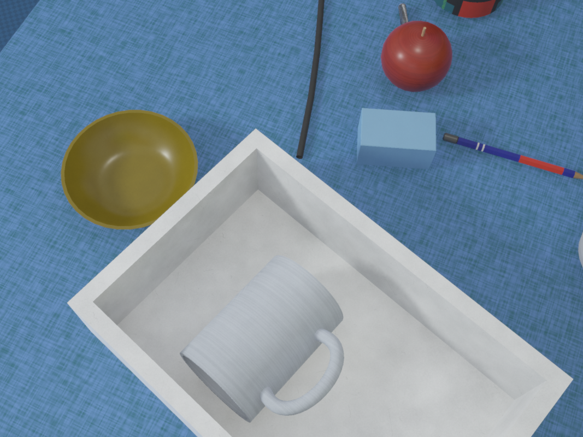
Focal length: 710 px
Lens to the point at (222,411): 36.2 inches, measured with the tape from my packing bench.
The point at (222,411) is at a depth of 36.2 inches.
